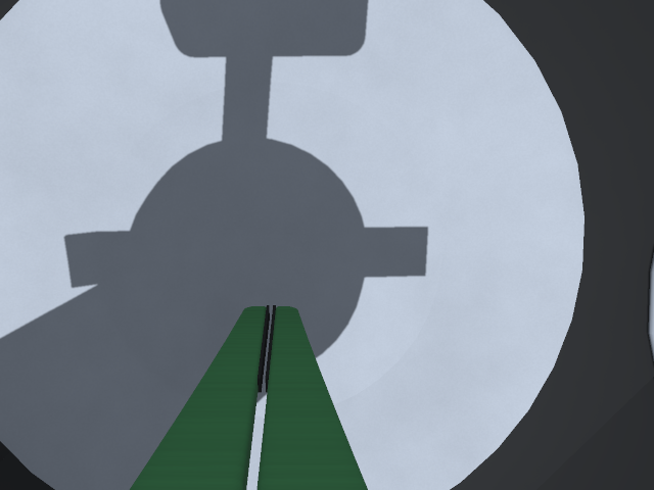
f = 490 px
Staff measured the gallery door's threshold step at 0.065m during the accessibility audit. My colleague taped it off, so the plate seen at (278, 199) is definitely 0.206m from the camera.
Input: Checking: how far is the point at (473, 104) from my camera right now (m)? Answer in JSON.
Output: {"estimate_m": 0.197}
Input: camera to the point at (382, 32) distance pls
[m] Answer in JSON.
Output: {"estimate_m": 0.189}
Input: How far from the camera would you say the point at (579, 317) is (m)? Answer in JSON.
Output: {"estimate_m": 0.237}
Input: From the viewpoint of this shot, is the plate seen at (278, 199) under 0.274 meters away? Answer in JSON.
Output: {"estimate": true}
